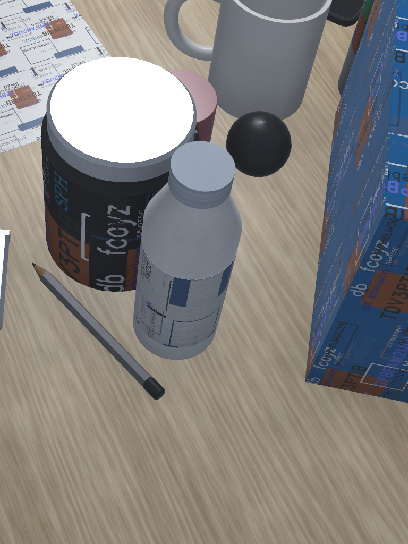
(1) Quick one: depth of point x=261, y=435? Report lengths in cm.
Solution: ~49.6 cm
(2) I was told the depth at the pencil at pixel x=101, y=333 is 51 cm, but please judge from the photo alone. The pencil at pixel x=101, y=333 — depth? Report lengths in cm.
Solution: ~51.1 cm
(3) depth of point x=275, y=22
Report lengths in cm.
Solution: ~55.1 cm
